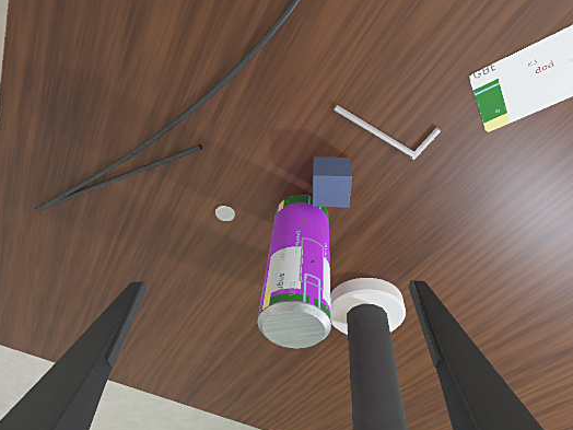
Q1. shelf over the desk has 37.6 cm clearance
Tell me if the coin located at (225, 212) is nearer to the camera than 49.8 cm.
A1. yes

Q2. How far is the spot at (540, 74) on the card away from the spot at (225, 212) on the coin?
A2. 29.3 cm

